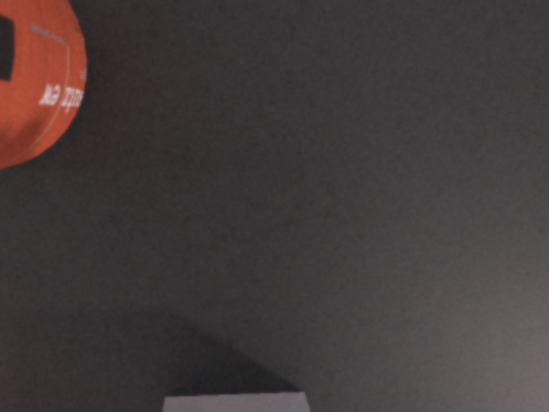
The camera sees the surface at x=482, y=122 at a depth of 18.9 cm.
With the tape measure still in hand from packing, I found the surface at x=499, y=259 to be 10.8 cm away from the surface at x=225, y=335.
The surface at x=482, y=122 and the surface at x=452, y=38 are 3.2 cm apart.
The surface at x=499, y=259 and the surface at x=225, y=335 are 10.8 cm apart.
